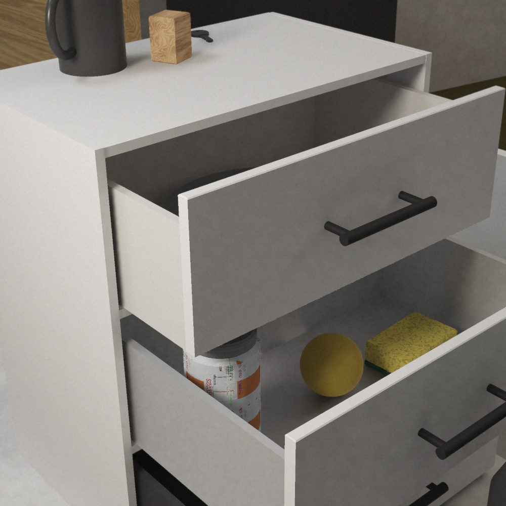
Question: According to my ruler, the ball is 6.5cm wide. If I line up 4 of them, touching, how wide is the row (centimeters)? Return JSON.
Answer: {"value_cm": 26}

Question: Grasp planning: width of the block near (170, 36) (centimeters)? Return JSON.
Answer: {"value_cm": 4.4}

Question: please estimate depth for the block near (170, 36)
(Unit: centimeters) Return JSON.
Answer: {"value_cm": 95.2}

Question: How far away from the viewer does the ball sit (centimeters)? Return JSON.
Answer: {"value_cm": 92.6}

